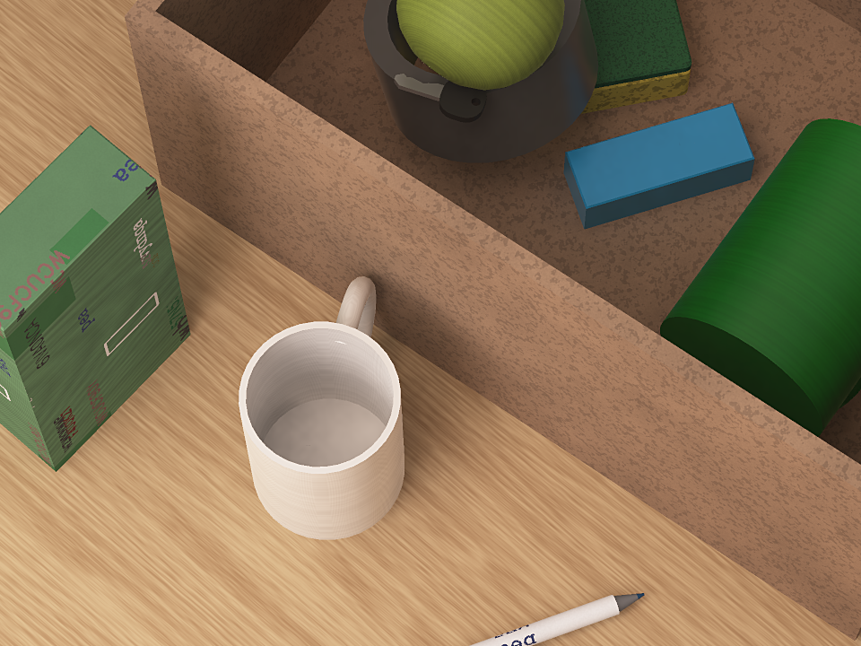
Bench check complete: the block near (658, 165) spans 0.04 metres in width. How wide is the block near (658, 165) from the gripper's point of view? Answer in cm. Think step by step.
Physical size ≈ 4.0 cm (your figure)
No estimate is needed, so the answer is 4.0 cm.
